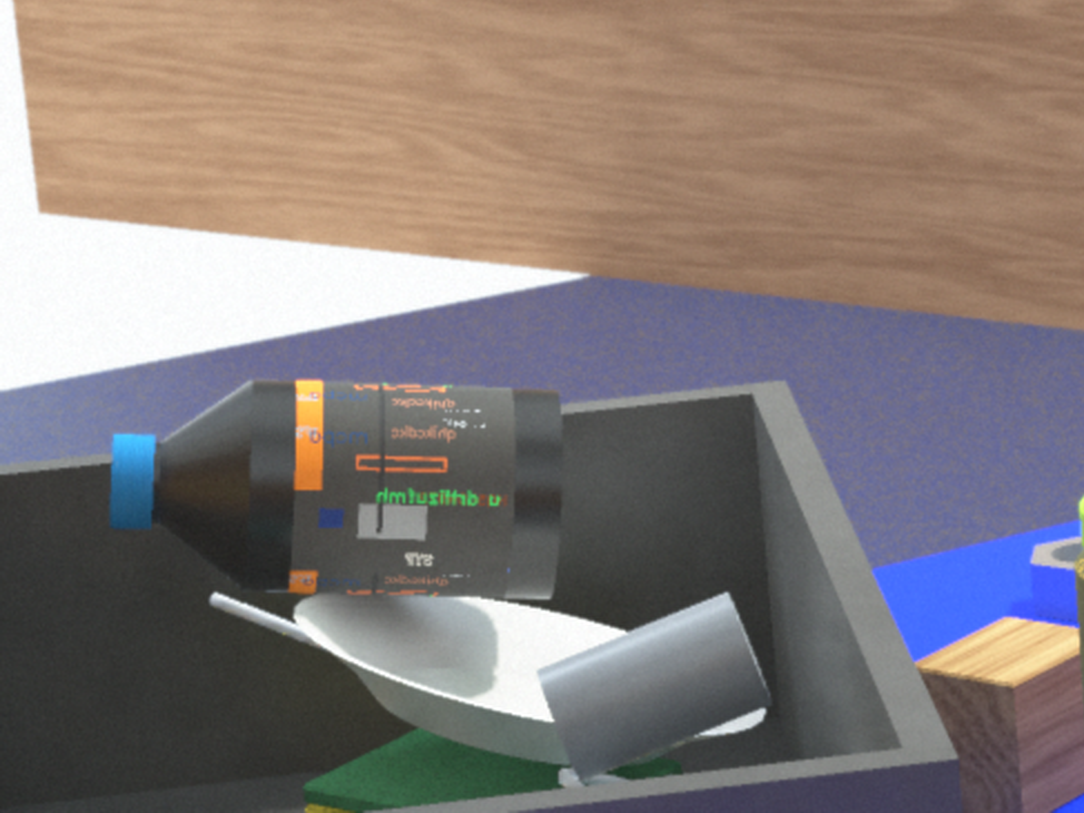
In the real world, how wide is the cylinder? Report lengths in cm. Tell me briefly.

Probably around 4 centimetres.

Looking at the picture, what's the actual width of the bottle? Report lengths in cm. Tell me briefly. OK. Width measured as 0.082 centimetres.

Roughly 7 centimetres. The 0.082 centimetres figure must have the wrong number or unit.

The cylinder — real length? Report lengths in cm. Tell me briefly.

It's 6 centimetres long.

